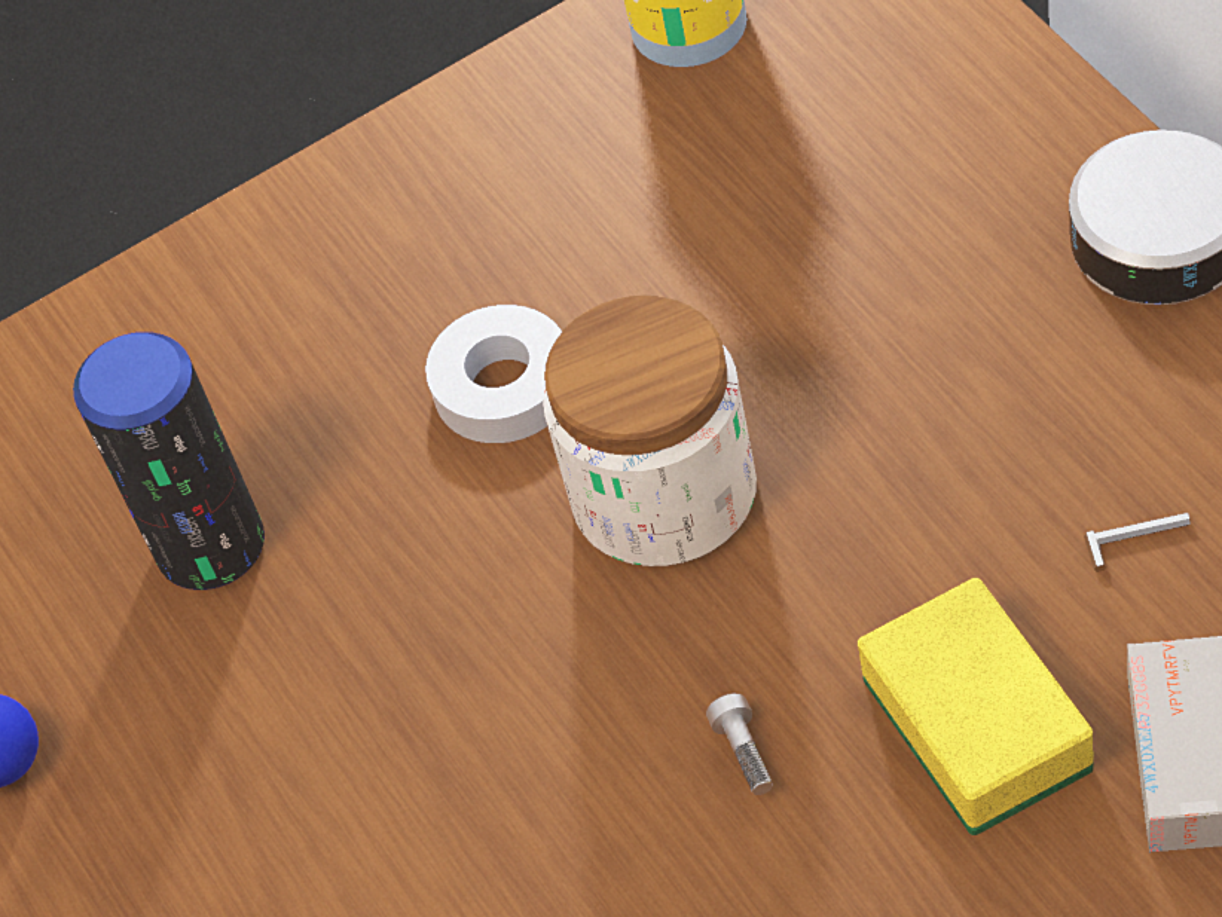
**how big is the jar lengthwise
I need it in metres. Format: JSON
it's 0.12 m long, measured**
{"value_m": 0.12}

